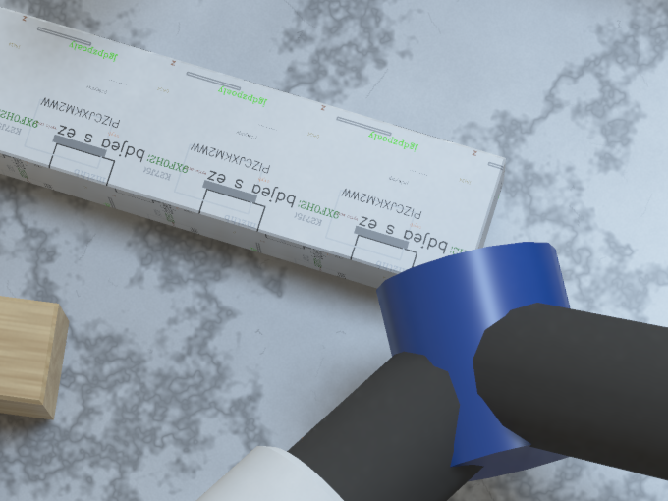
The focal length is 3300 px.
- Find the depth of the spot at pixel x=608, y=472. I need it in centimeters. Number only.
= 110.3
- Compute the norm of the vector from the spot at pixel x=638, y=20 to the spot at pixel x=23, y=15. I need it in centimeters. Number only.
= 21.1
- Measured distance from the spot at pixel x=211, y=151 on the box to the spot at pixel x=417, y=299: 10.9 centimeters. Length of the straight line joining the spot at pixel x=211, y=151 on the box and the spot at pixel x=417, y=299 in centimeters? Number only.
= 10.9
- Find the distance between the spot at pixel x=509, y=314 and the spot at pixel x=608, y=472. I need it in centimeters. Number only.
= 11.7
